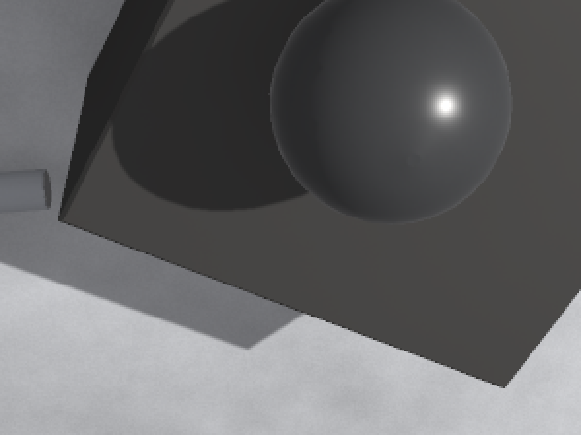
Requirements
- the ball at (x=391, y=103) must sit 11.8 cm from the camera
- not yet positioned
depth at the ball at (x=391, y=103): 14.7 cm
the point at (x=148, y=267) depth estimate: 28.7 cm
